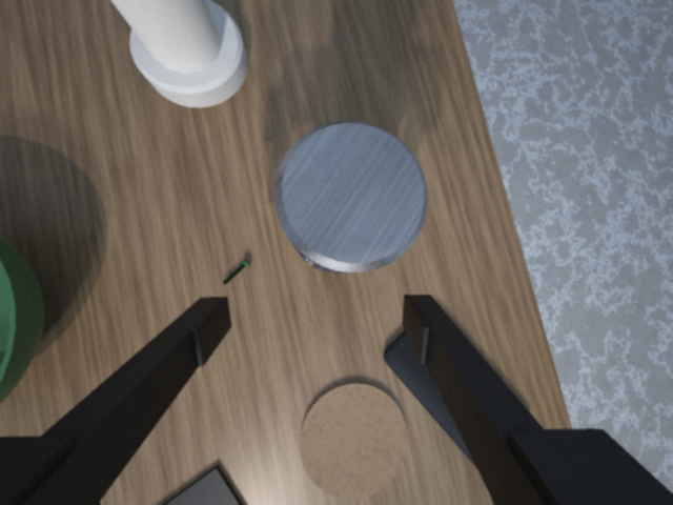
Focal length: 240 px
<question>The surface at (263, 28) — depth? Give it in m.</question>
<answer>The z-distance from the camera to the surface at (263, 28) is 0.23 m.</answer>
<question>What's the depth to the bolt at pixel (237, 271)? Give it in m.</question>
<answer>The bolt at pixel (237, 271) is at a depth of 0.204 m.</answer>
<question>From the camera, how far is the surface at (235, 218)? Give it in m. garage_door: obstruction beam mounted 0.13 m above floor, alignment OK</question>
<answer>In camera coordinates, the surface at (235, 218) has a depth of 0.213 m.</answer>
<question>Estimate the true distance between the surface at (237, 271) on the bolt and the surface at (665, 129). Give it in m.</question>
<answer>Going straight from the surface at (237, 271) on the bolt to the surface at (665, 129) covers 1.737 m.</answer>
